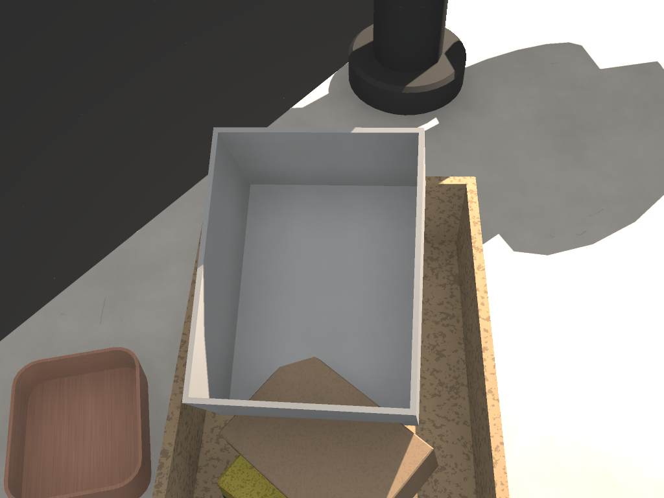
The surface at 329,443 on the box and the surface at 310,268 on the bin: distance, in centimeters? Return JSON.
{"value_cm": 11.6}
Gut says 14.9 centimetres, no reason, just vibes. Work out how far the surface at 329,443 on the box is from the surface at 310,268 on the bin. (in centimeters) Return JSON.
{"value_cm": 11.6}
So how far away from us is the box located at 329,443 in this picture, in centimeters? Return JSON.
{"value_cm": 45.7}
